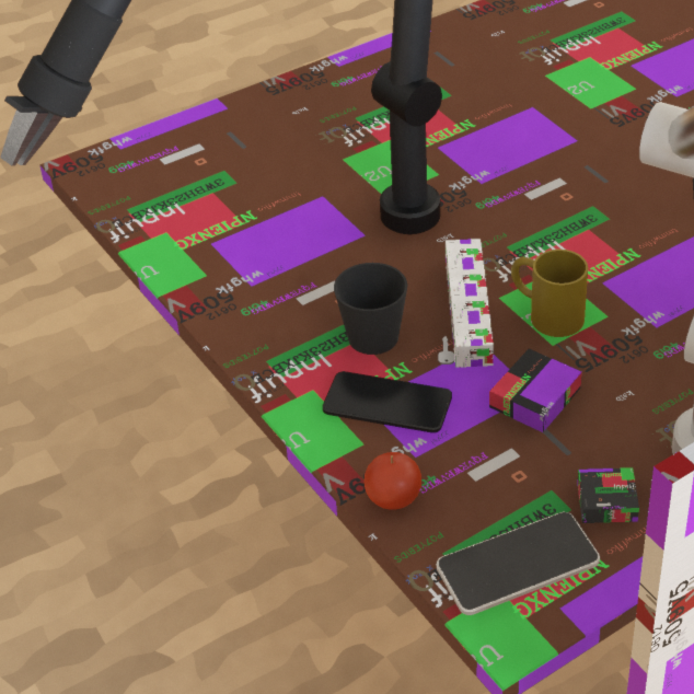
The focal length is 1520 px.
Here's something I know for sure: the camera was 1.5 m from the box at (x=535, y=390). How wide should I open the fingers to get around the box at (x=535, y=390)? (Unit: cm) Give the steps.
Distance ≈ 150.0 cm (as stated)
Endpoints: (510, 368), (560, 410)
Apparent size = sqrt((560 - 510)^2 + (410 - 368)^2) = 65 px
True size = distance * apparent size / focal length = 150.0 * 65 / 1520 = 6.4 cm
